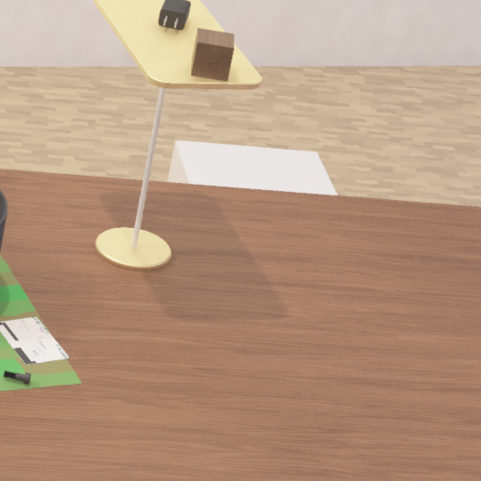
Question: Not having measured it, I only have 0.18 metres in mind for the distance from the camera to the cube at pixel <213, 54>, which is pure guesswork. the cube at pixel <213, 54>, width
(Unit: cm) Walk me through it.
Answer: Depth ≈ 202.5 cm
Opposite edges: (192, 51), (232, 58)
Size in pixels = √((232 − 192)² + (58 − 51)²) = 41 px
Focal length ≈ 1850 px
Actual size = depth × size in pixels / focal length = 202.5 × 41 / 1850 = 4.5 cm
